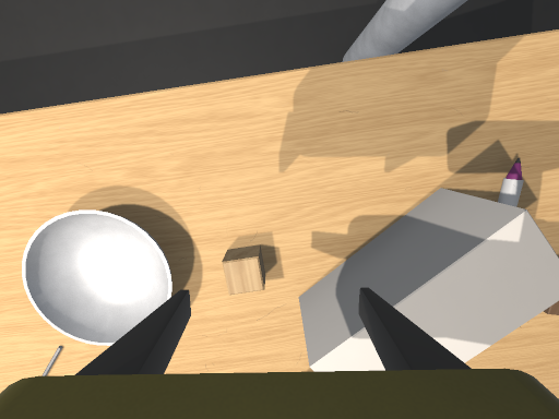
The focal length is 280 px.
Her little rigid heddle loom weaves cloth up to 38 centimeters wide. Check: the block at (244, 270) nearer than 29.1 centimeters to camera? yep
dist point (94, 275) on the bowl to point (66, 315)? 4 centimeters
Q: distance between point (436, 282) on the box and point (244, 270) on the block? 14.3 centimeters
